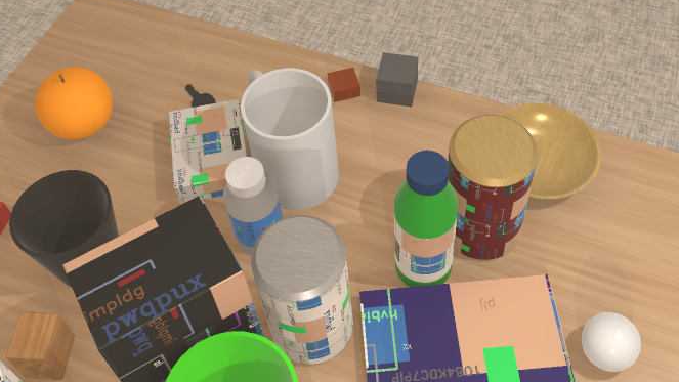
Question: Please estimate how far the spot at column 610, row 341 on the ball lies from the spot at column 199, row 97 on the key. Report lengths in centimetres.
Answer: About 43.7 cm

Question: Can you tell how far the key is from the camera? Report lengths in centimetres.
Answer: About 81.6 cm

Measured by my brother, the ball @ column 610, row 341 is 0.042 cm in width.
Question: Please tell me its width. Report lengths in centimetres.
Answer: Roughly 4.1 cm. The 0.042 cm figure must have the wrong number or unit.

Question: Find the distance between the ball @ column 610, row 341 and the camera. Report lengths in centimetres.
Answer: About 60.4 cm

